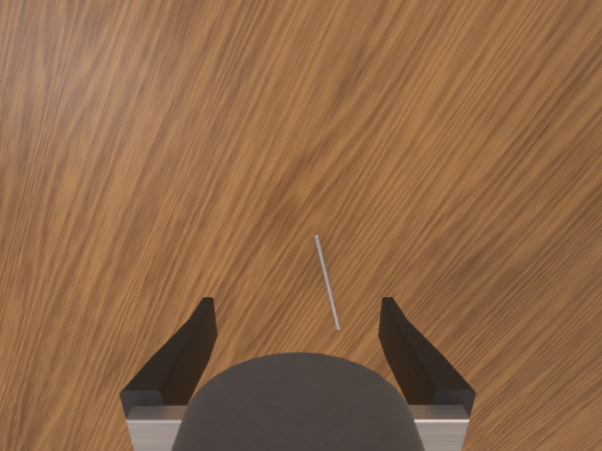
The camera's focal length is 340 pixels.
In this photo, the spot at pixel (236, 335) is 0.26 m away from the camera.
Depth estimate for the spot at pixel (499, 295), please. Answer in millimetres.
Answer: 252 mm.
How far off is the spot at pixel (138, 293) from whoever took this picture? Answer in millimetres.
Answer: 244 mm.
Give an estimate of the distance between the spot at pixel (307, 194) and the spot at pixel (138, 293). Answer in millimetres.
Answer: 144 mm.
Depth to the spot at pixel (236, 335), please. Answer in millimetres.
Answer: 260 mm.
